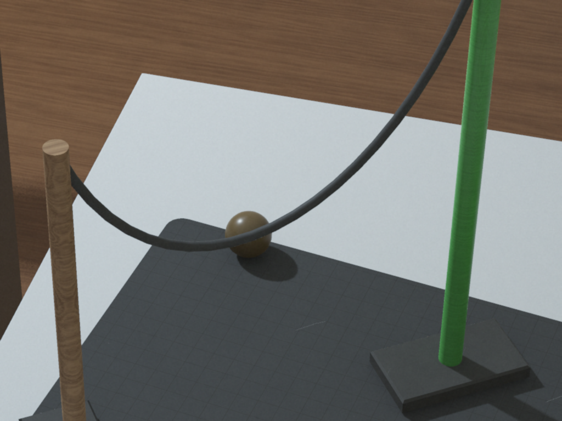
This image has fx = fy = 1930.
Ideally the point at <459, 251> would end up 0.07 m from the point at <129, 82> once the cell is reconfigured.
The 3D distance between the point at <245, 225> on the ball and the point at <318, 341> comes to 0.13 m.
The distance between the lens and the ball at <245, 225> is 1.74 m.
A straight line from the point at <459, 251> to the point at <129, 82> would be 1.57 m long.
